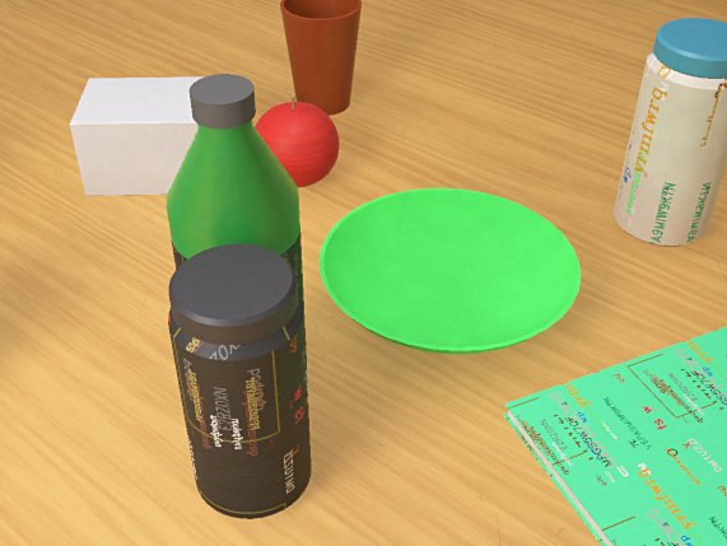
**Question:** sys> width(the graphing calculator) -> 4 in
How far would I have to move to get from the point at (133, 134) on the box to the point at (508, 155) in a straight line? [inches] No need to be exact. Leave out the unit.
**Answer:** 12

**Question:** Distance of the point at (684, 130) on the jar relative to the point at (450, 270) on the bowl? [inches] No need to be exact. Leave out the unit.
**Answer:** 7

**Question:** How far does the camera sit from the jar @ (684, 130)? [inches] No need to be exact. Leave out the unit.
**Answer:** 23

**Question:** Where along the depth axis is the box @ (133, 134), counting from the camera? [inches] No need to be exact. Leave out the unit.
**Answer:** 27

